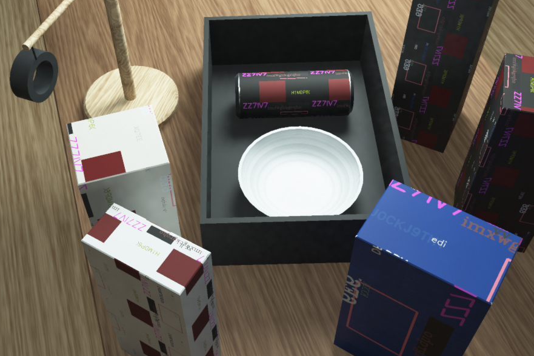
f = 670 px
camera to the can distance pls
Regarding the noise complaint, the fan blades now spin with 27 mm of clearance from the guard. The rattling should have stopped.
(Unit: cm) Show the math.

True span ≈ 5.1 cm
Edges: (293, 71), (295, 116)
Span in the image = sqrt((295 - 293)^2 + (116 - 71)^2) = 45 px
Depth = focal length * true span / span in the image = 670 * 5.1 / 45 = 75.9 cm
